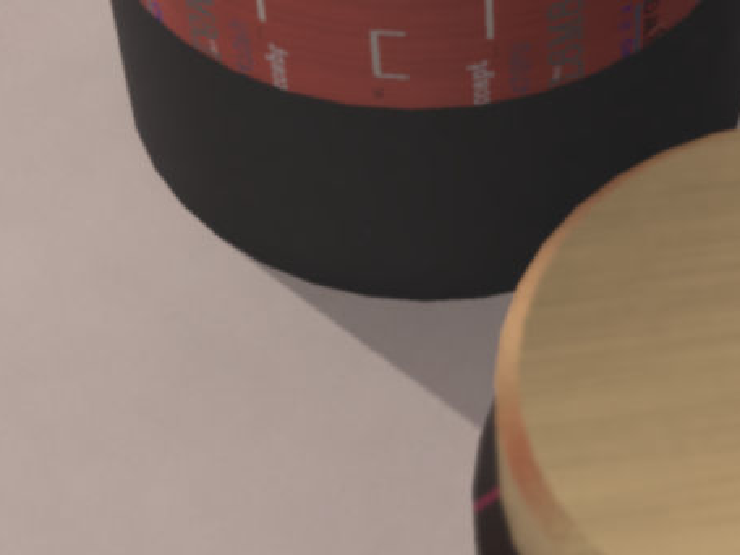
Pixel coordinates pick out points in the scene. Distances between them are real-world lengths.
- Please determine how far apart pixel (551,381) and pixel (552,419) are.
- 0.4 cm
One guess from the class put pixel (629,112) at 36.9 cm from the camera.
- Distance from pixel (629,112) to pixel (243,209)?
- 5.4 cm
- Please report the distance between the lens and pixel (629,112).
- 37.9 cm
